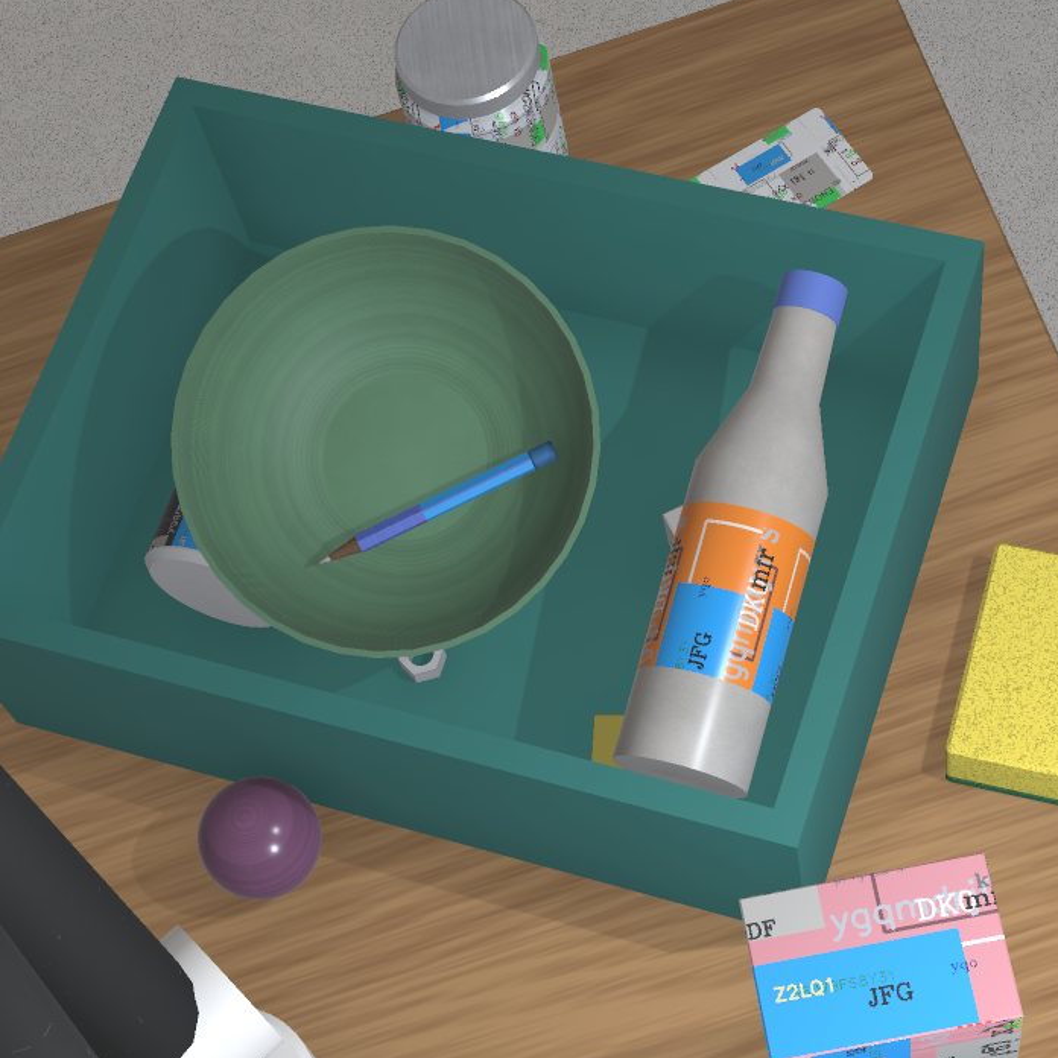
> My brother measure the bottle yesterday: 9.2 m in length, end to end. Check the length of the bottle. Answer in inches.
It looks closer to 9.2 inches, so I'd double-check that 9.2 m.
